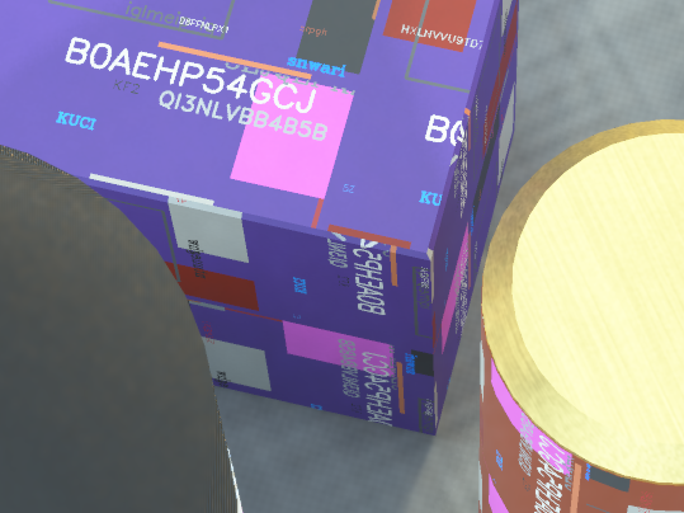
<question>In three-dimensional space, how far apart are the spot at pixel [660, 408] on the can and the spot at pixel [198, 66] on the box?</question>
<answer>Approximately 4.5 in.</answer>
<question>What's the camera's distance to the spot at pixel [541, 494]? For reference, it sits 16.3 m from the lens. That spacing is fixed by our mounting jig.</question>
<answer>That 16.3 m doesn't fit this picture. I'd estimate 16.3 in.</answer>
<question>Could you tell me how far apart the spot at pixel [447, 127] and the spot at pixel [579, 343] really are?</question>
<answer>The distance is about 3.1 in.</answer>
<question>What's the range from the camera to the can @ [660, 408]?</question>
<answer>Maybe 15.2 in.</answer>
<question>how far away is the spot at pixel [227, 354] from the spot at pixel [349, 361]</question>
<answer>Just about 1 in.</answer>
